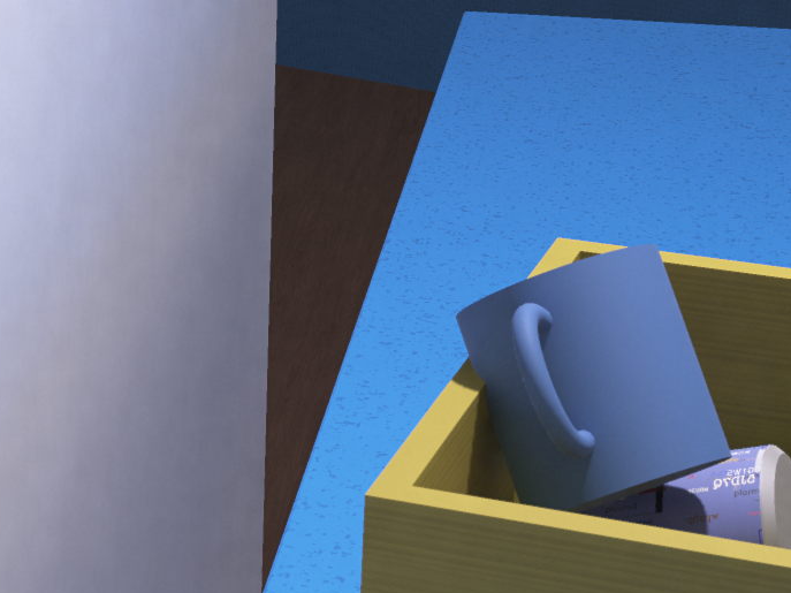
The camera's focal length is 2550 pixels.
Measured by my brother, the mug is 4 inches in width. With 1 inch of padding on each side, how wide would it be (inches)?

6 inches

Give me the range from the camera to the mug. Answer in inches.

roughly 47.4 inches

